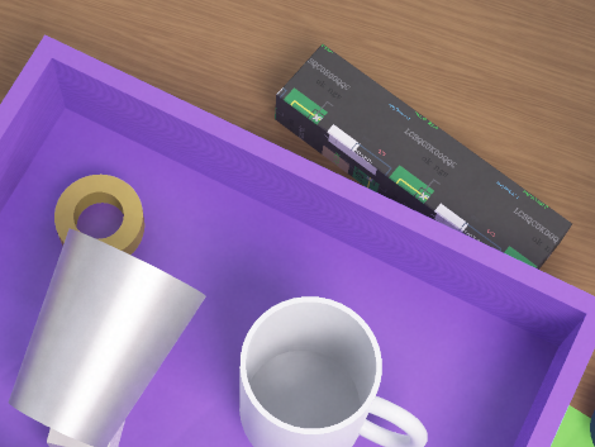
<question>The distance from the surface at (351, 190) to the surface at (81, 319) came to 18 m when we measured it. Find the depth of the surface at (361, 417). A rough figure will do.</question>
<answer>74 centimetres</answer>
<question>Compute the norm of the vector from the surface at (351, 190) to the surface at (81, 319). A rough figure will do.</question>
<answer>18 m can't be right. It looks like about 18 centimetres.</answer>
